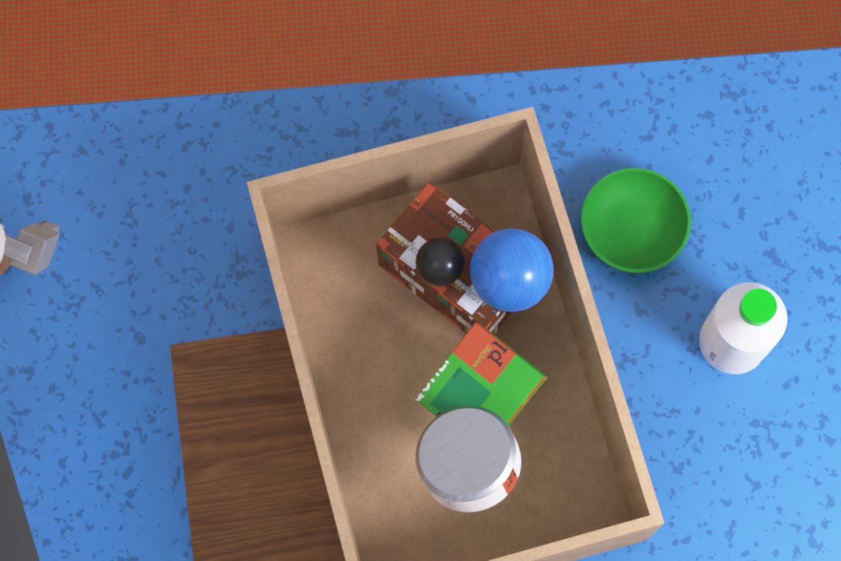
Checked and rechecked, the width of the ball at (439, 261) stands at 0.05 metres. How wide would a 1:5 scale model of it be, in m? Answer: 0.01
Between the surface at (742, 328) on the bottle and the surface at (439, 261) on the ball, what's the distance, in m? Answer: 0.32
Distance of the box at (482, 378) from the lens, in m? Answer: 1.67
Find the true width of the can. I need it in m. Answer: 0.1
